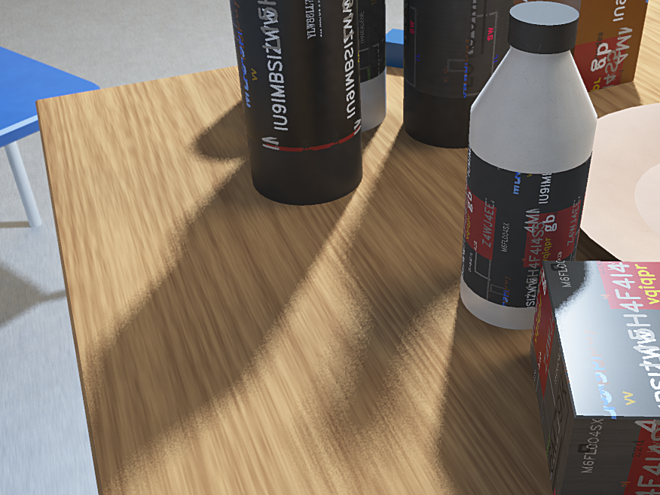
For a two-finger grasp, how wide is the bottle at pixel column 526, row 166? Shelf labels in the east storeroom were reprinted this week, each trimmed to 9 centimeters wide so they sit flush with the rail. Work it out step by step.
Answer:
Distance ≈ 37.3 cm
Edges: (468, 155), (588, 174)
Apparent size = √((588 − 468)² + (174 − 155)²) = 121 px
Focal length ≈ 790 px
Actual size = distance × apparent size ÷ focal length = 37.3 × 121 ÷ 790 = 5.7 cm
